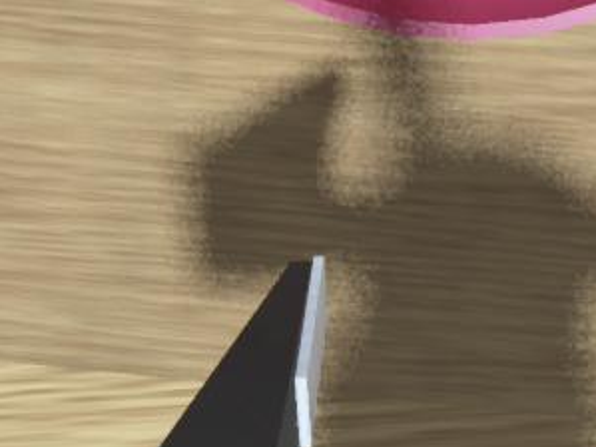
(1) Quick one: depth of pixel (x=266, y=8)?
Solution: Roughly 245 mm
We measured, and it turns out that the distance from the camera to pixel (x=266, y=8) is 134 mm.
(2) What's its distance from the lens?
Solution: 134 mm
